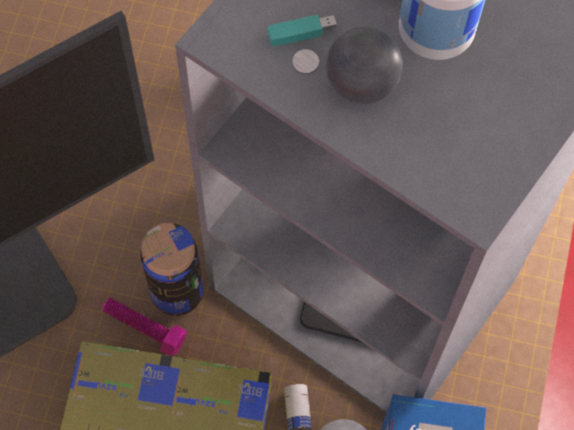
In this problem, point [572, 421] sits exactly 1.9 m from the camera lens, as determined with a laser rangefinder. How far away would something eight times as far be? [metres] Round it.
That comes to 15.2 m.
